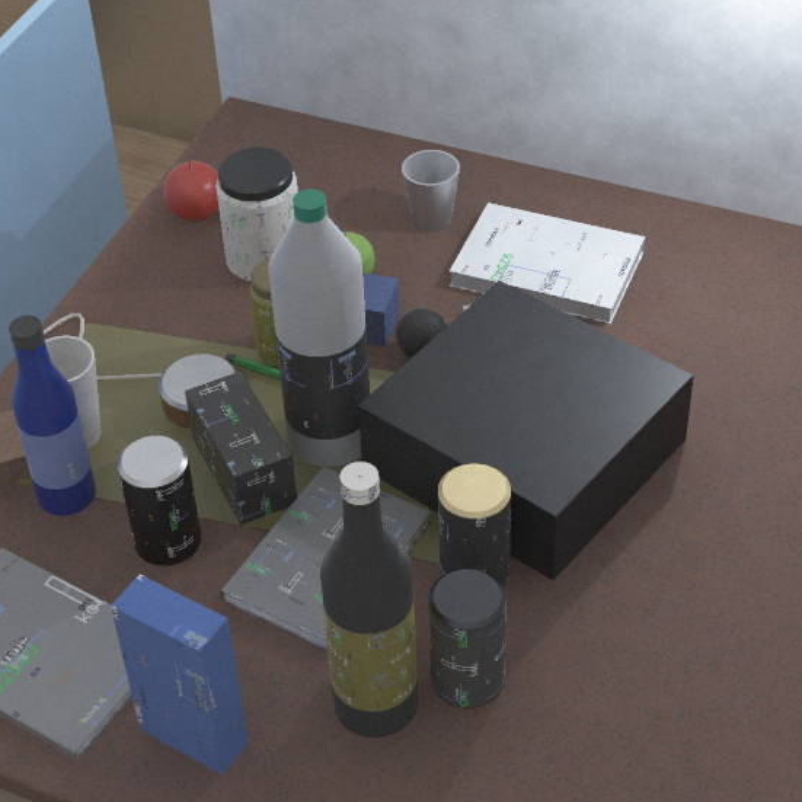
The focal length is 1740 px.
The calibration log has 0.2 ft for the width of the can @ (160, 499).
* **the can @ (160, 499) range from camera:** 5.1 ft
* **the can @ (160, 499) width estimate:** 0.2 ft
